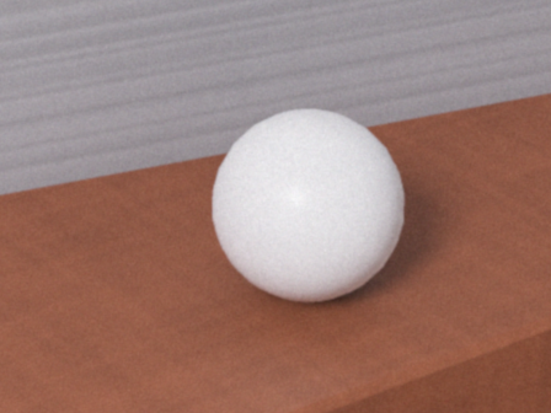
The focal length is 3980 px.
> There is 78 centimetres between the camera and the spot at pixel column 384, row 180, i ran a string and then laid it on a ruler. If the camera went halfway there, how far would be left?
39 centimetres.
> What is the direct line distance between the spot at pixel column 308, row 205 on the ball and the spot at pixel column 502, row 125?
About 10.6 centimetres.
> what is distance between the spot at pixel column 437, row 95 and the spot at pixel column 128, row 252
About 9.3 centimetres.
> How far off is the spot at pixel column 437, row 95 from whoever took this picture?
About 87 centimetres.
